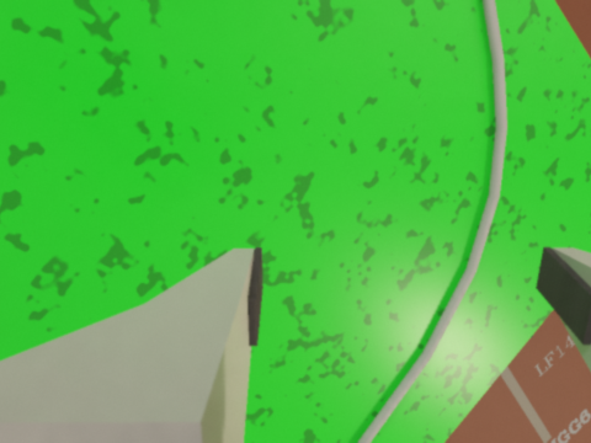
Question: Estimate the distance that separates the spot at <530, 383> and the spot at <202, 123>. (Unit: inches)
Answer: 8.1 inches

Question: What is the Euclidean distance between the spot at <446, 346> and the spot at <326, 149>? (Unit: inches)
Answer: 4.3 inches

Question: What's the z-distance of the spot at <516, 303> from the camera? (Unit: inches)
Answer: 10.1 inches

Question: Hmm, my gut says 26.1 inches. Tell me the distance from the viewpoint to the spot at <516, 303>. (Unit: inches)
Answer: 10.1 inches

